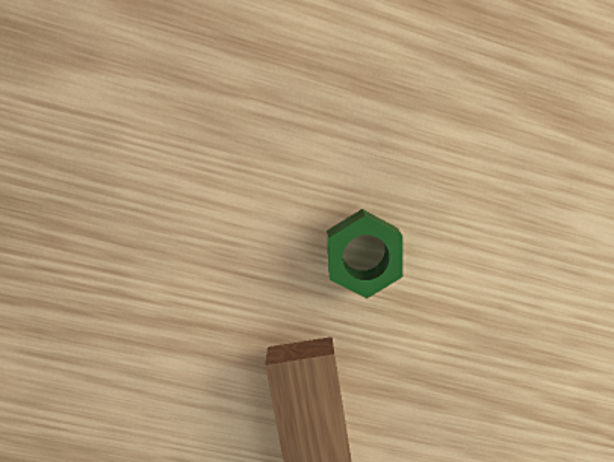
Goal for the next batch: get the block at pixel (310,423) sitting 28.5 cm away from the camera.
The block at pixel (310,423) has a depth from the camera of 25.4 cm.
